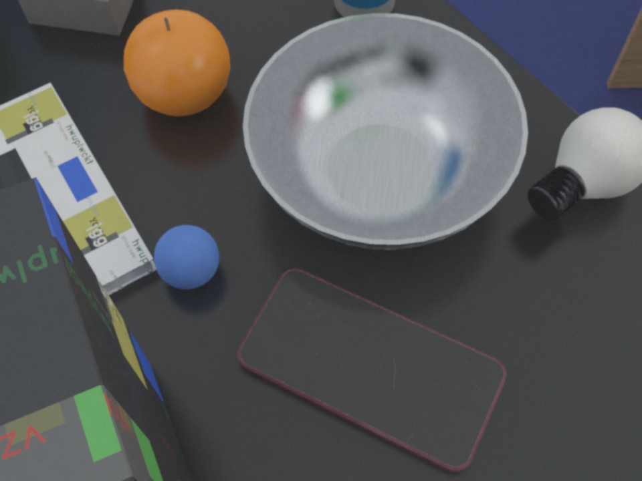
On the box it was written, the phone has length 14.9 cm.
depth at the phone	47.5 cm
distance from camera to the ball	47.9 cm
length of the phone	14.9 cm
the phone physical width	7.2 cm
